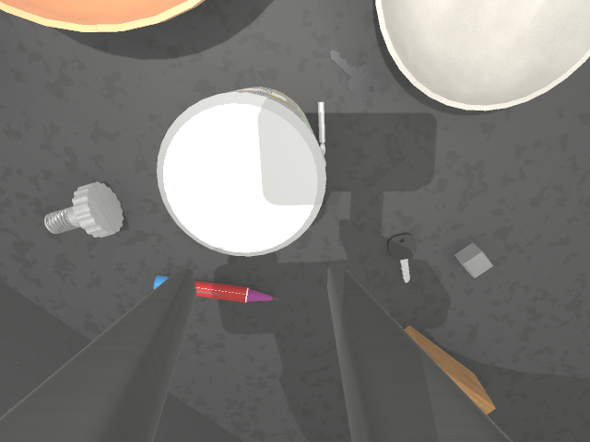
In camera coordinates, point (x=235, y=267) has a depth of 0.29 m.
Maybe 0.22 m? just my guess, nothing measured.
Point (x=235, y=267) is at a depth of 0.29 m.
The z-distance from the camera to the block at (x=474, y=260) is 0.27 m.
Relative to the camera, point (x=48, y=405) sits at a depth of 0.07 m.
